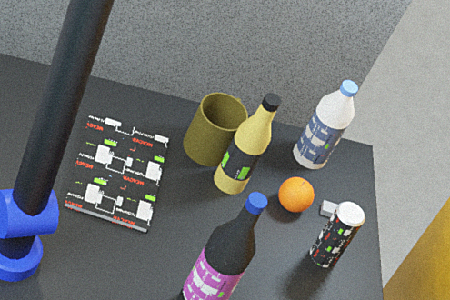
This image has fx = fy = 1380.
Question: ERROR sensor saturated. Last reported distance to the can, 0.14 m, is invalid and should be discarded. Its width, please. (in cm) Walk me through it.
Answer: Distance from the camera ≈ 240.6 cm
Endpoints: (325, 226), (349, 242)
Apparent size = √((349 - 325)² + (242 - 226)²) = 29 px
True size = distance from the camera × apparent size / focal length = 240.6 × 29 / 1380 = 5.1 cm
